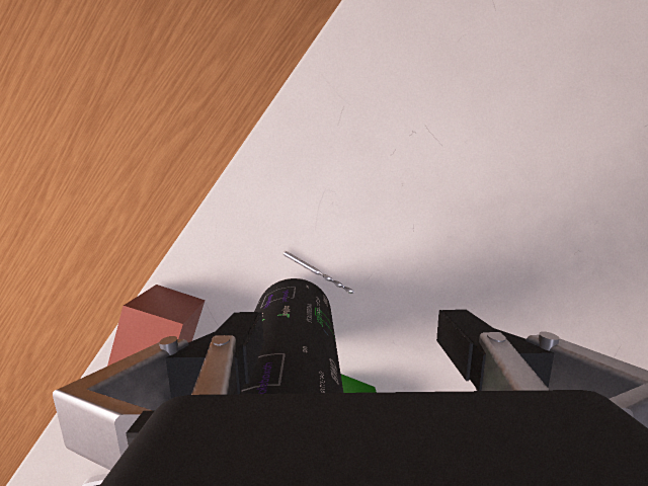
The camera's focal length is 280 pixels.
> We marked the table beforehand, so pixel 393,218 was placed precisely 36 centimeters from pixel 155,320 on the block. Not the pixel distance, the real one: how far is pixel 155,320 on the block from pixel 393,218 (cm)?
36 centimeters
